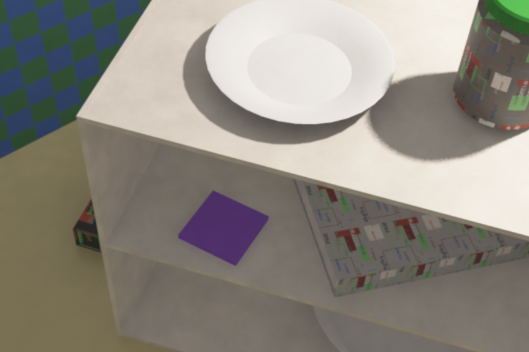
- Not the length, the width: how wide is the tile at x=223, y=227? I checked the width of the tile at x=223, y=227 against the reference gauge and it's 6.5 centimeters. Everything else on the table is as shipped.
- The span of the tile at x=223, y=227 from edge to edge is 6.5 centimeters.
